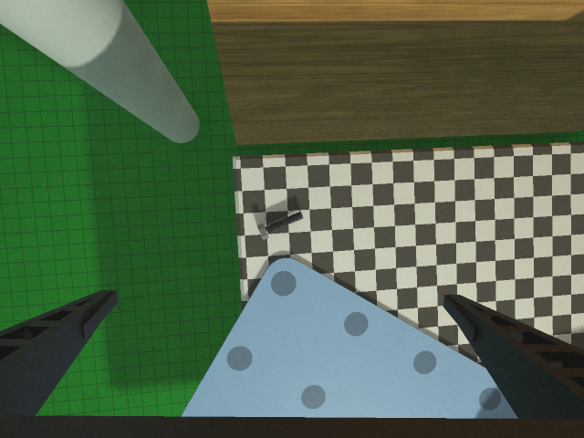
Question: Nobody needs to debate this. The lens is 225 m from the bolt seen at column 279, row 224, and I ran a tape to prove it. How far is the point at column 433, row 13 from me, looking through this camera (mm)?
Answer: Approximately 276 millimetres.

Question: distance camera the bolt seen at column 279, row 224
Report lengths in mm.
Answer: I think there's been a mix-up: it looks like 225 millimetres, not 225 m.

